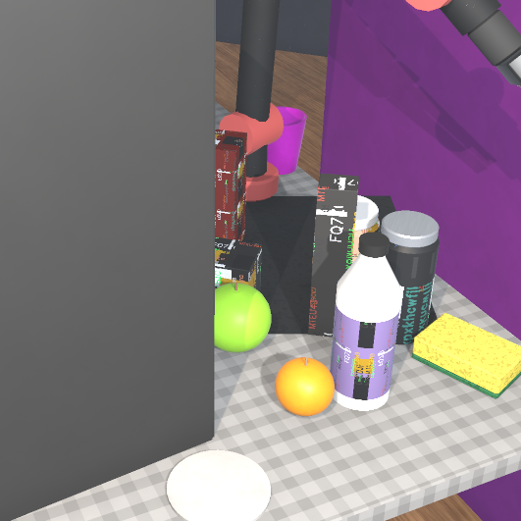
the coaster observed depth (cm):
88.2
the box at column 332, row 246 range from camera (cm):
103.6
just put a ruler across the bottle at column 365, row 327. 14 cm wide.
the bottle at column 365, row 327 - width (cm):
14
